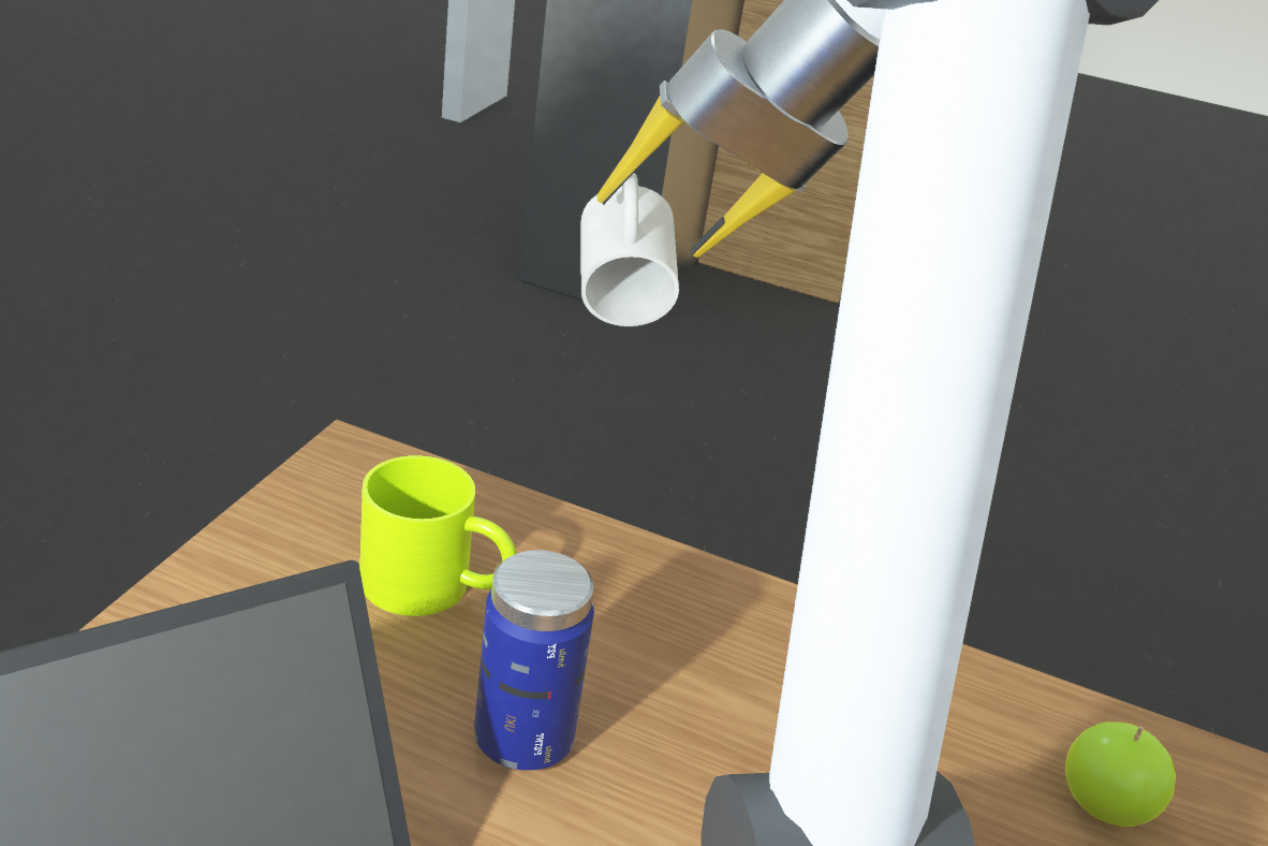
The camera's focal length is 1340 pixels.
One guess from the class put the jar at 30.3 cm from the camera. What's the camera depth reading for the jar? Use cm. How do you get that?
Actual size ≈ 5.9 cm
Edges: (480, 653), (585, 666)
Size in the image = √((585 - 480)² + (666 - 653)²) = 106 px
Distance from the camera = focal length × actual size / size in the image = 1340 × 5.9 / 106 = 74.6 cm
